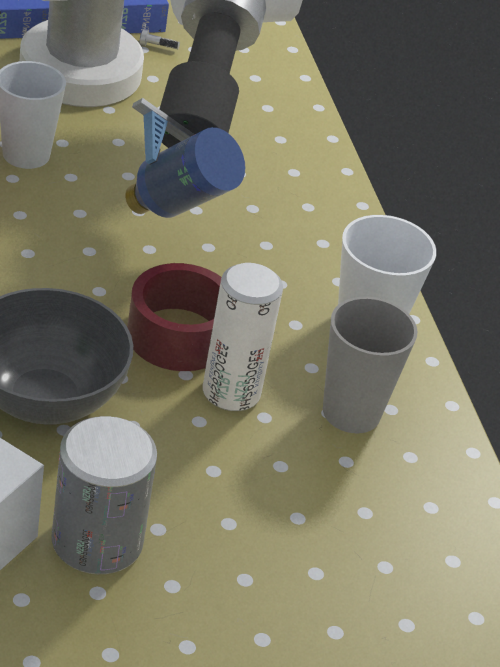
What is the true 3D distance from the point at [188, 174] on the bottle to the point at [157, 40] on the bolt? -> Estimated: 0.45 metres.
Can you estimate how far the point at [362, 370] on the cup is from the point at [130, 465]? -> Approximately 0.25 metres.
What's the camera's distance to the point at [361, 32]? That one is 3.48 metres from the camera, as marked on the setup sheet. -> The answer is 3.48 metres.
